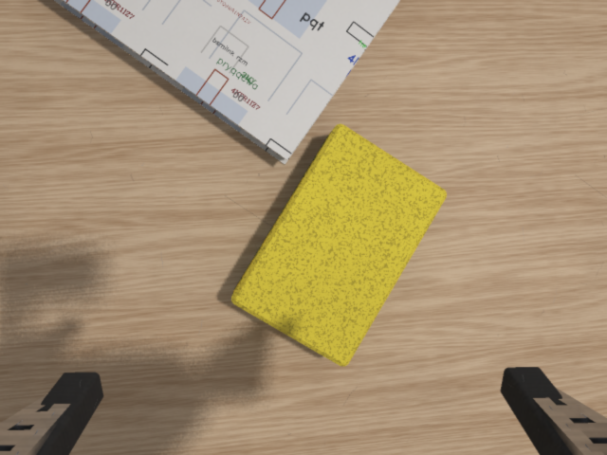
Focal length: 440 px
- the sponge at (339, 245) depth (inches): 8.1
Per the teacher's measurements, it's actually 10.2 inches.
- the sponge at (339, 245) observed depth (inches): 10.2
